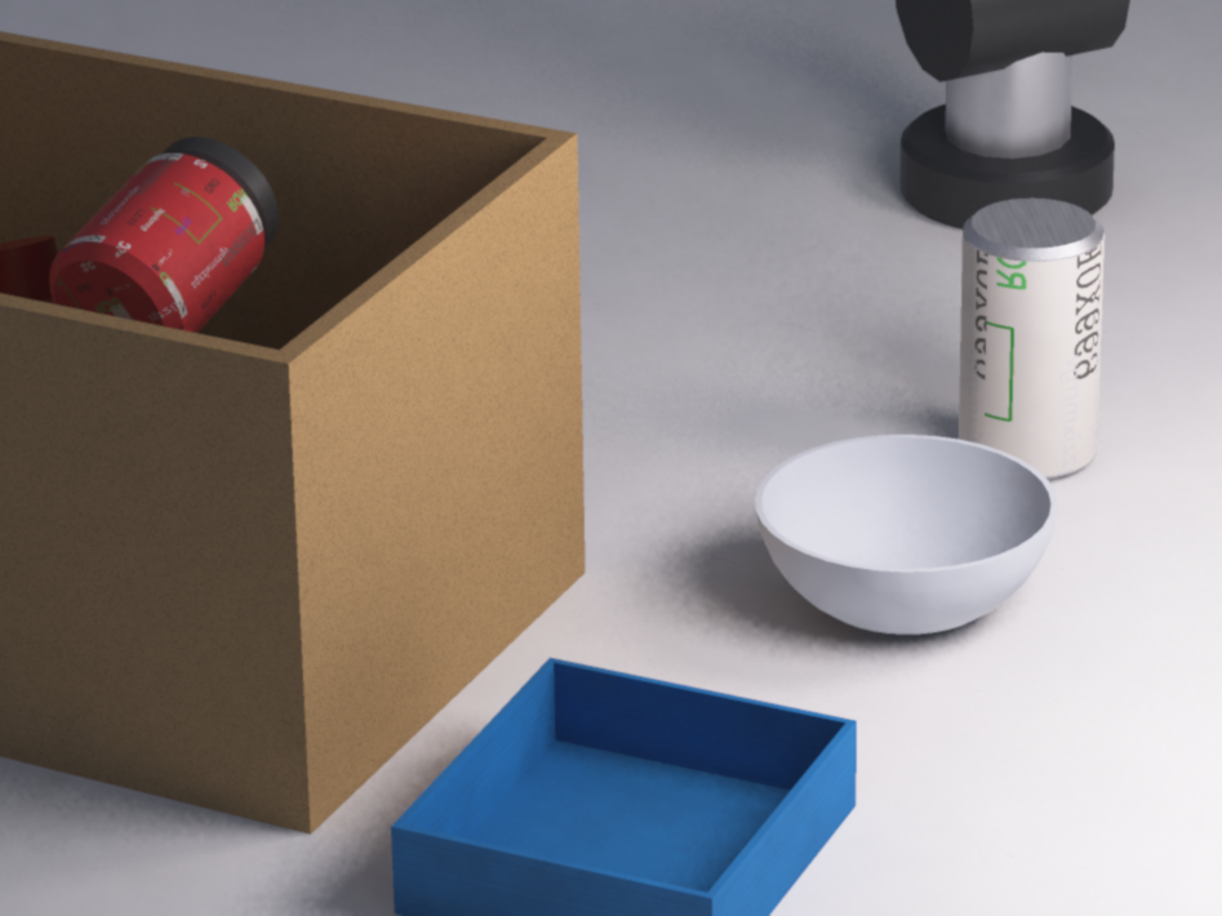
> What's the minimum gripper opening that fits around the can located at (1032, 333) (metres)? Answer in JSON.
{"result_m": 0.07}
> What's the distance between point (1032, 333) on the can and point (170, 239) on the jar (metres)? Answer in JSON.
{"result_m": 0.42}
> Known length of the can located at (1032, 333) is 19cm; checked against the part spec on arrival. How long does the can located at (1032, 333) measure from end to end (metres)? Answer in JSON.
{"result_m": 0.19}
